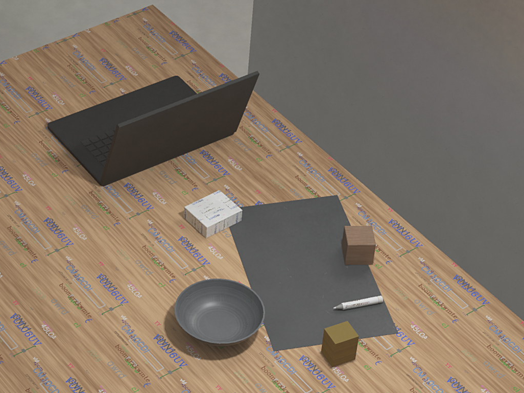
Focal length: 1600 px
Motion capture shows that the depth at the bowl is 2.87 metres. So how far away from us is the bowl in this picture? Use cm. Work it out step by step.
Distance ≈ 287.0 cm (your figure)
There's nothing to calculate: the depth is 287.0 cm.
